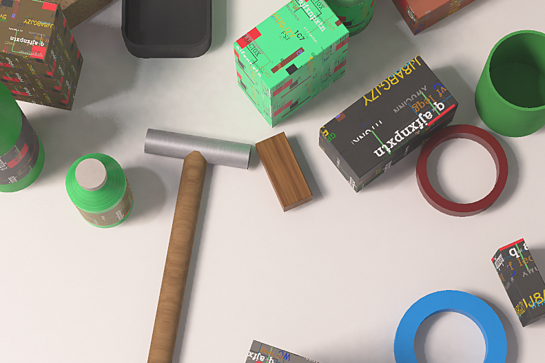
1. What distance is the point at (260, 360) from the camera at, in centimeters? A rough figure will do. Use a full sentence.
The z-distance from the camera to the point at (260, 360) is 152 cm.
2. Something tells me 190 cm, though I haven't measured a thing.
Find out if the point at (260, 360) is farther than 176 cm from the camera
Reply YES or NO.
NO.
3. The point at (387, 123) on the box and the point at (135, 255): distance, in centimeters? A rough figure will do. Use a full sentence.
The distance from the point at (387, 123) on the box to the point at (135, 255) is 30 cm.
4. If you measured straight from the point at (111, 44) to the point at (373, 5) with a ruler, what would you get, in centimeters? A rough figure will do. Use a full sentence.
The point at (111, 44) and the point at (373, 5) are 28 cm apart.
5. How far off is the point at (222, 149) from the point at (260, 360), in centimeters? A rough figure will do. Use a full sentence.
The segment joining the point at (260, 360) and the point at (222, 149) has a length of 29 cm.
